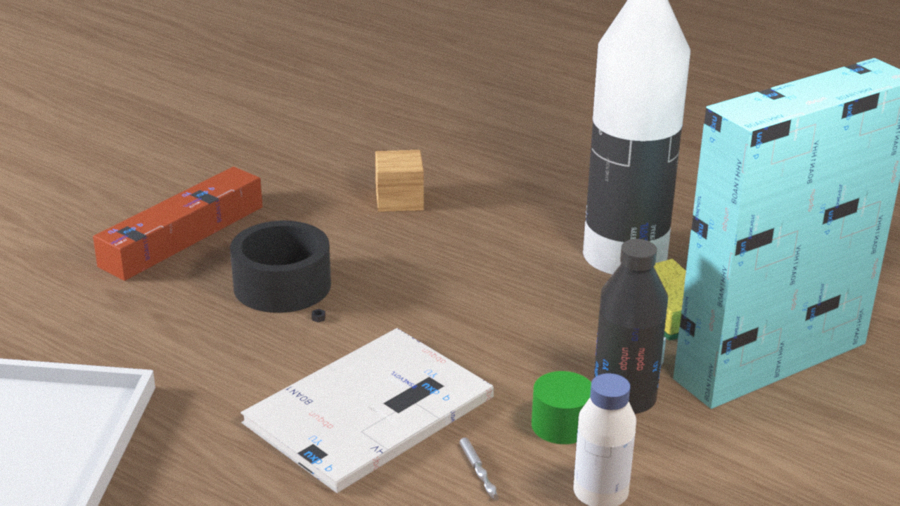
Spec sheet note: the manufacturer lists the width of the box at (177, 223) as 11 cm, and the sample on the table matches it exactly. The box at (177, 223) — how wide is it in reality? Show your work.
True size = 11.0 cm (from the question)
Answer: 11.0 cm
